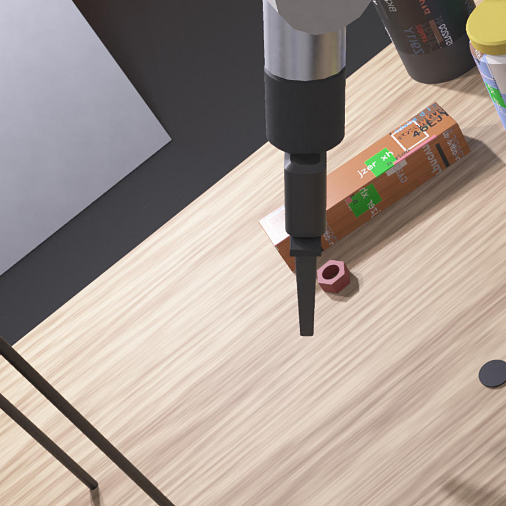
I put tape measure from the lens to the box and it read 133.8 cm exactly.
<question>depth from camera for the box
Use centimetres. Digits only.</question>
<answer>133.8</answer>
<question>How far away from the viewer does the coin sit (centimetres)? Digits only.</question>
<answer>114.2</answer>
